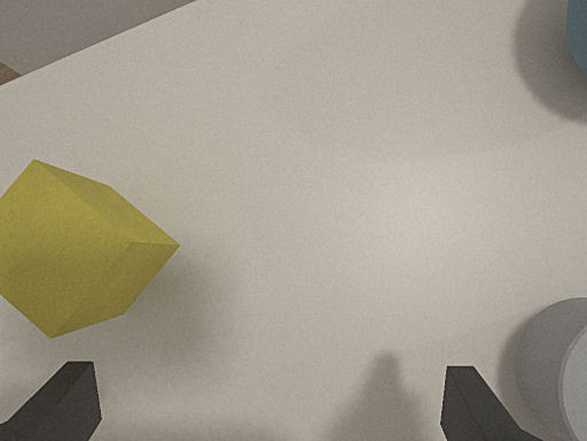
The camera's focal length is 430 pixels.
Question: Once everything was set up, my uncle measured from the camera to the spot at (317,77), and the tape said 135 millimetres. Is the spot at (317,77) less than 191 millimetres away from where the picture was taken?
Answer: yes

